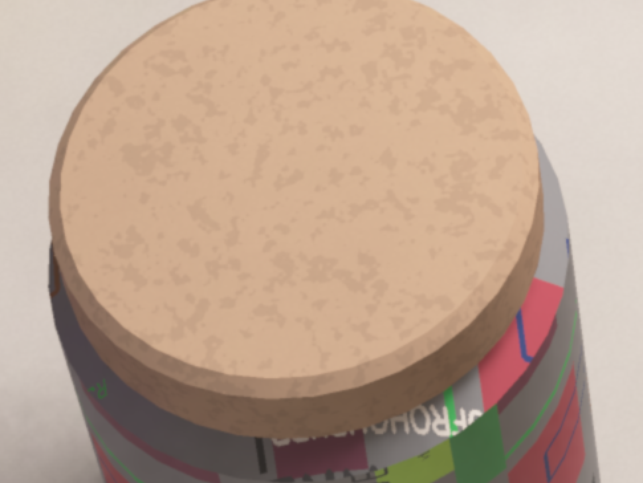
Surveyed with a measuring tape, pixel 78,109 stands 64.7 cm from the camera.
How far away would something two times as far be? 129.4 cm
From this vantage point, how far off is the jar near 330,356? 62.1 cm
